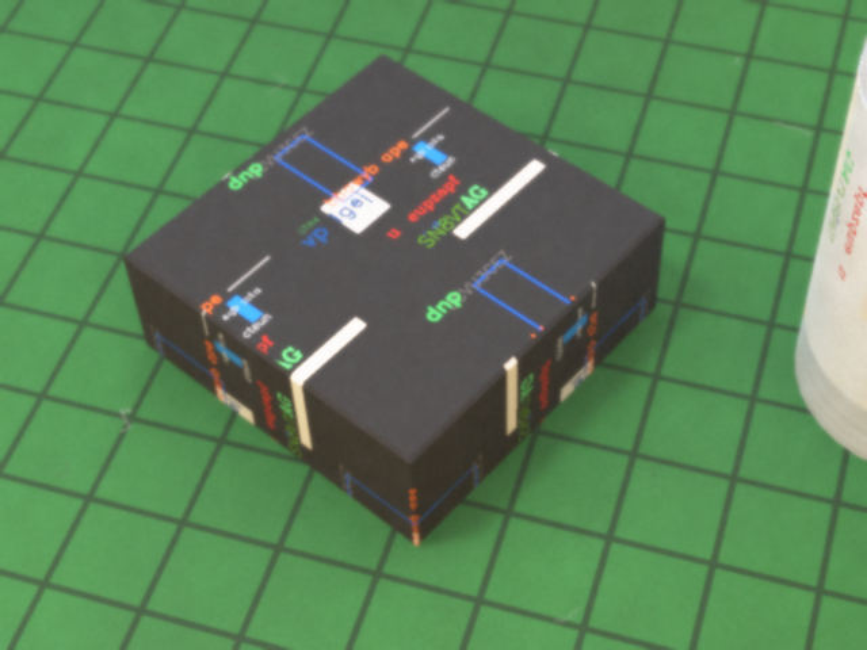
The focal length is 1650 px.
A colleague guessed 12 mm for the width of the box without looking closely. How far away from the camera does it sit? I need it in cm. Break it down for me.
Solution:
True span ≈ 8.1 cm
Edges: (245, 161), (563, 399)
Span in the image = √((563 - 245)² + (399 - 161)²) = 397 px
Distance = focal length · true span / span in the image = 1650 · 8.1 / 397 = 33.7 cm
